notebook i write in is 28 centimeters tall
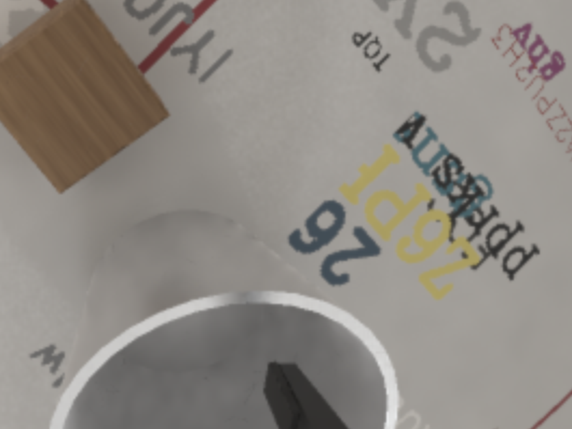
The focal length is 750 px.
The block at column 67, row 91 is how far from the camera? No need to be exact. 19 centimeters
